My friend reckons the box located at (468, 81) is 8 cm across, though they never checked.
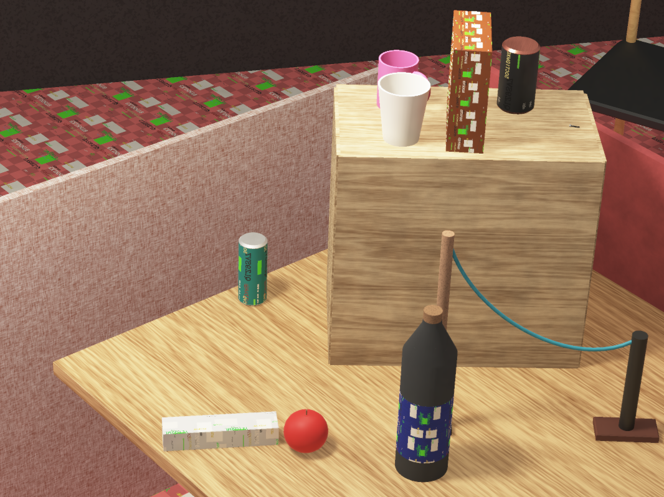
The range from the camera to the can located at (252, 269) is 330 cm.
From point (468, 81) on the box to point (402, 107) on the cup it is 12 cm.
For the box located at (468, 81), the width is 7 cm.
